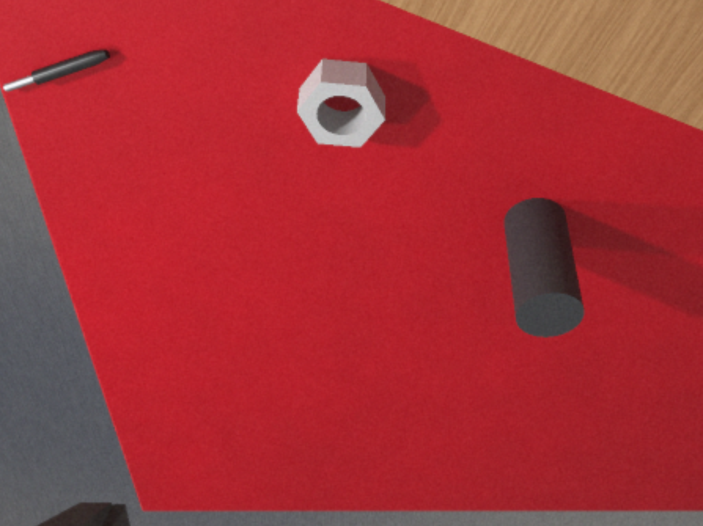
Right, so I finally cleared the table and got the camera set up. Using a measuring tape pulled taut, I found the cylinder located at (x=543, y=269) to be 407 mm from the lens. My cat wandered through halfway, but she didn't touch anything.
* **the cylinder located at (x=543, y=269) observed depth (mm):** 407
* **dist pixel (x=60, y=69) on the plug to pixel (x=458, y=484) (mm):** 419
